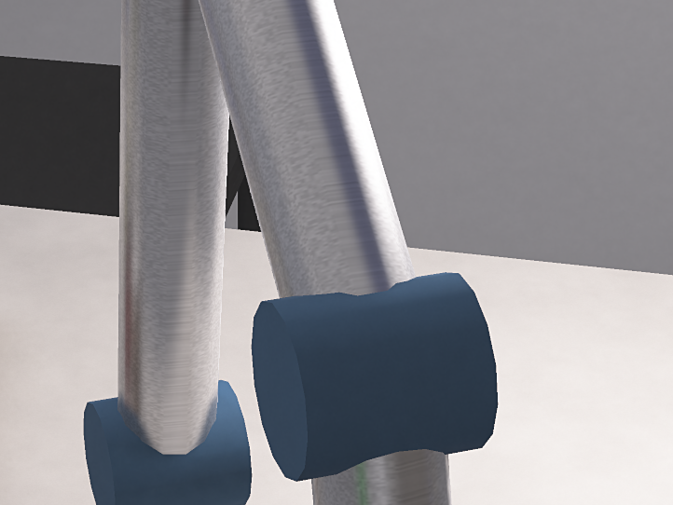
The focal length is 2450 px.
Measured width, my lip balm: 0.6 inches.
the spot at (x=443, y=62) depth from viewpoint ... 151.1 inches.
